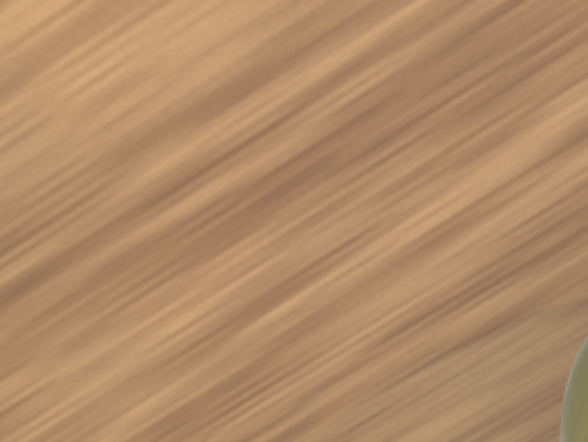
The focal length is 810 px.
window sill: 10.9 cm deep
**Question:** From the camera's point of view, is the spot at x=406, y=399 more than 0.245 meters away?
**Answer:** no

